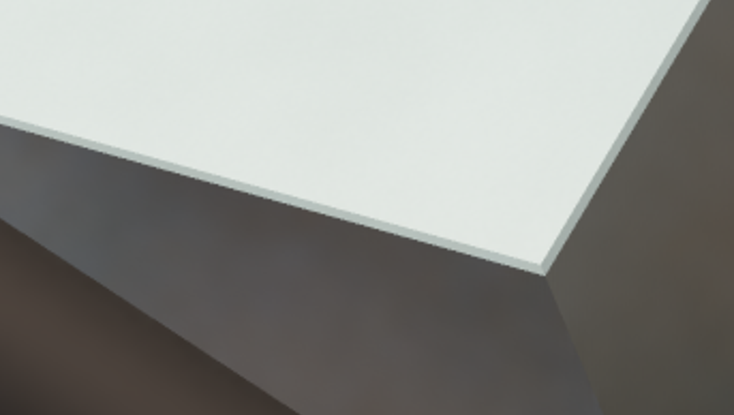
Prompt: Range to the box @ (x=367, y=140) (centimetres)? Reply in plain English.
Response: Seen from the camera, the box @ (x=367, y=140) lies at a depth of 32.6 centimeters.

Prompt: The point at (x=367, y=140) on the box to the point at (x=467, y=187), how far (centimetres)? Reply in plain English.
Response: The Euclidean distance from the point at (x=367, y=140) on the box to the point at (x=467, y=187) measures 1.7 centimeters.

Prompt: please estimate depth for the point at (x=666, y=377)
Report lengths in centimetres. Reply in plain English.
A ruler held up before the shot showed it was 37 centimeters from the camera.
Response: In camera coordinates, the point at (x=666, y=377) has a depth of 37 centimeters.

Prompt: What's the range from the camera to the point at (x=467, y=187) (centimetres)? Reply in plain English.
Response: The point at (x=467, y=187) has a depth from the camera of 34.5 centimeters.

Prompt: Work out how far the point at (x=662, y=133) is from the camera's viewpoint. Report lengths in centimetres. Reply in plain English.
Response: The camera sees the point at (x=662, y=133) at a depth of 35.1 centimeters.

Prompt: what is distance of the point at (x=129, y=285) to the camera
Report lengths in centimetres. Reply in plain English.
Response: The distance between the lens and the point at (x=129, y=285) is 40.4 centimeters.

